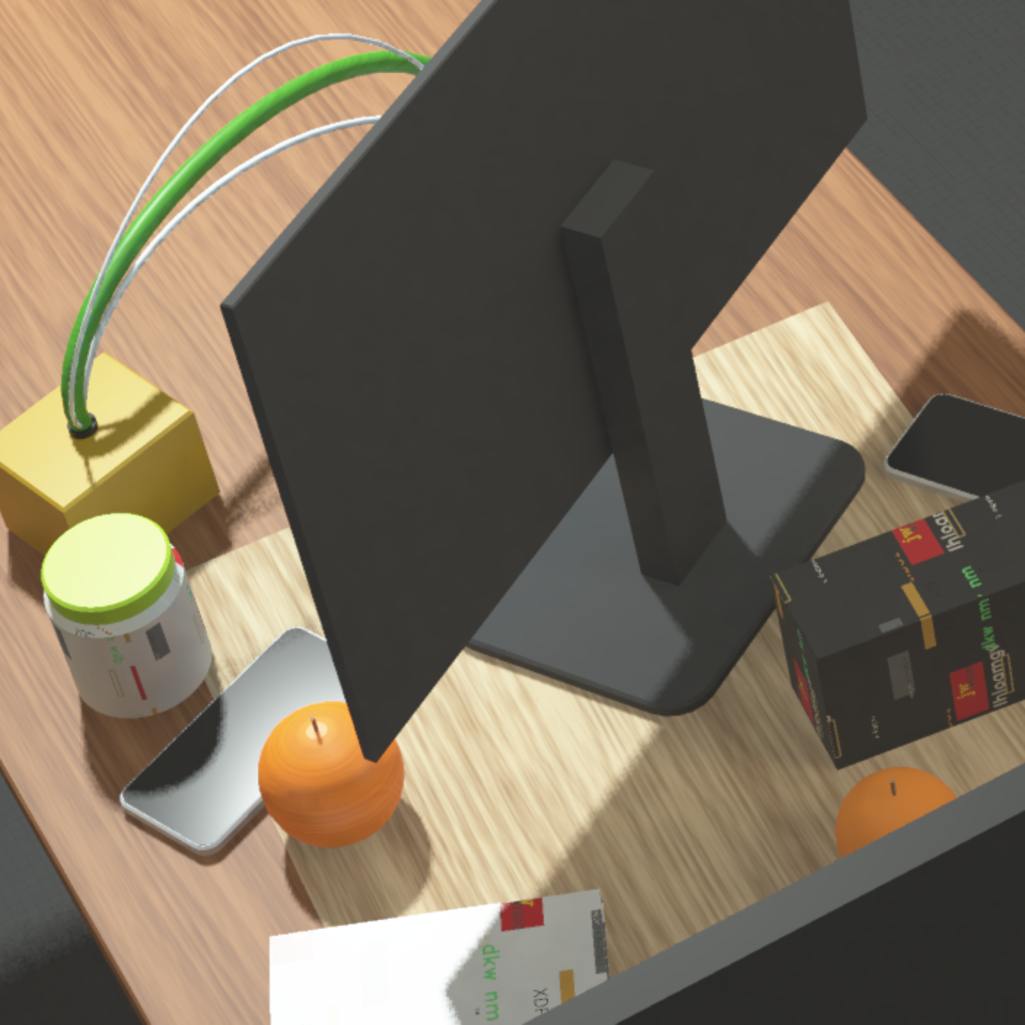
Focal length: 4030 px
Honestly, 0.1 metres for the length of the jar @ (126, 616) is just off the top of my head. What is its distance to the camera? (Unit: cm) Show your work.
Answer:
Physical span ≈ 11.6 cm
Endpoints: (90, 519), (158, 711)
Span in the image = √((158 − 90)² + (711 − 519)²) = 204 px
Distance from the camera = focal length × physical span / span in the image = 4030 × 11.6 / 204 = 229.2 cm
